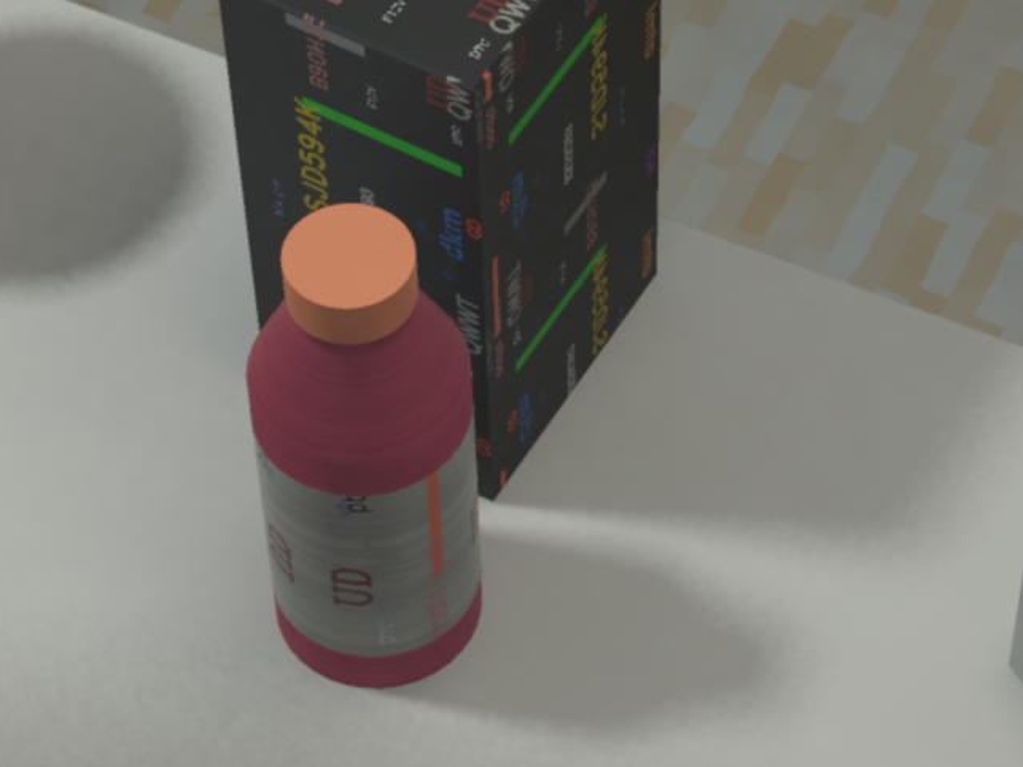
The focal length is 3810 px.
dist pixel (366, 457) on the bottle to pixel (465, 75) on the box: 3.5 inches
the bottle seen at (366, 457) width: 2 inches
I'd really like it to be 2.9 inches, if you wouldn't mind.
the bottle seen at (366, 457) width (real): 2 inches
